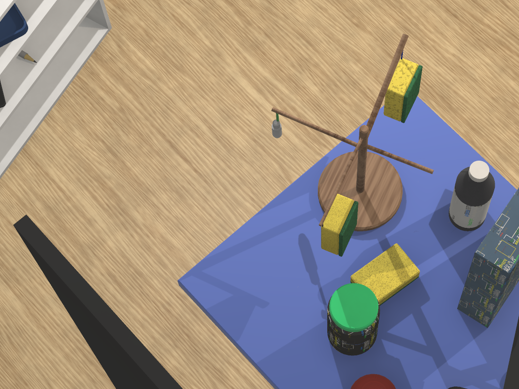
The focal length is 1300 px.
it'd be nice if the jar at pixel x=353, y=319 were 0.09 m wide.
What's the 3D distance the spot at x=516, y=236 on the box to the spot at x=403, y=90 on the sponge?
My estimate is 0.31 m.
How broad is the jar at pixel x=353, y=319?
I'd estimate 0.08 m.
